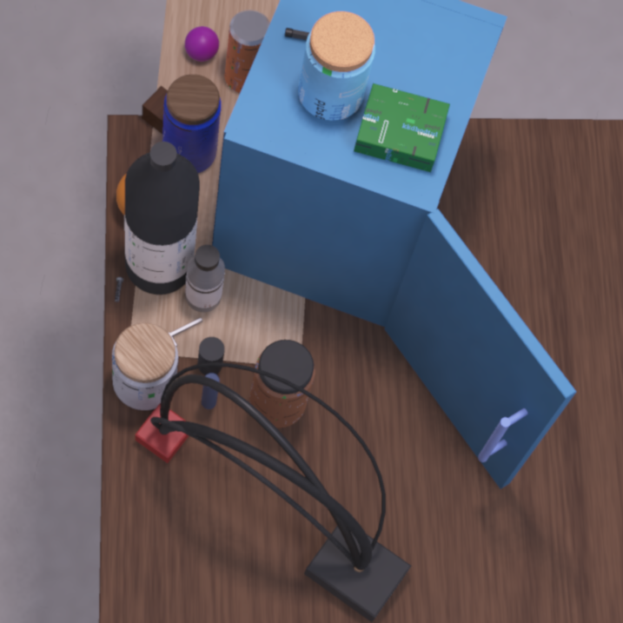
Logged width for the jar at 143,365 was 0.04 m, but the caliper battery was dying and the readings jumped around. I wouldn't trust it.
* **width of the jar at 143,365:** 0.08 m
